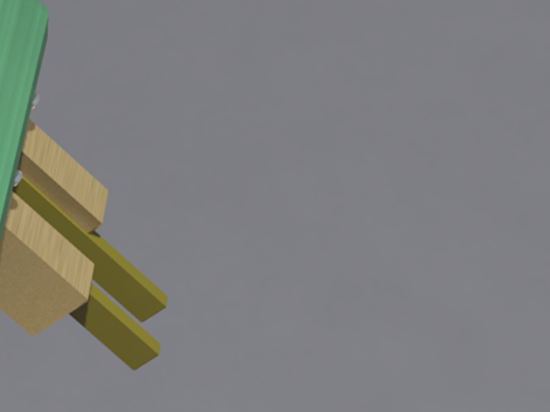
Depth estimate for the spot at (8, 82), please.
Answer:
732 mm
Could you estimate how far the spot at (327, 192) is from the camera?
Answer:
2308 mm
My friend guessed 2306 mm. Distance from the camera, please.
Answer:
2308 mm
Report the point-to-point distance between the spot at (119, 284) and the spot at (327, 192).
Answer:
1536 mm
